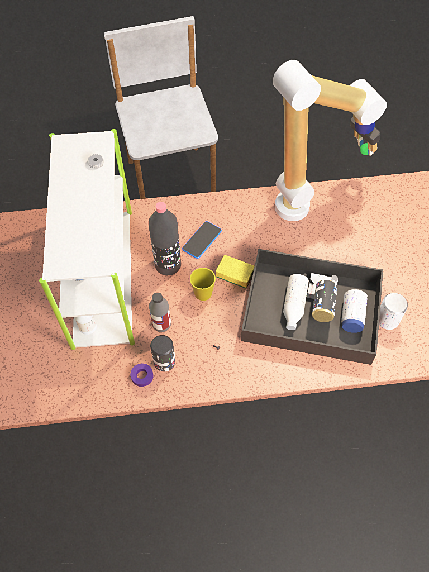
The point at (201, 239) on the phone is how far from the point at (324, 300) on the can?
About 0.49 m.
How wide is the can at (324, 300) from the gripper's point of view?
About 0.06 m.
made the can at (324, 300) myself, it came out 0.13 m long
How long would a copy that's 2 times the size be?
0.26 m.
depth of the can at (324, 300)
About 1.83 m.
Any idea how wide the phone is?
About 0.07 m.
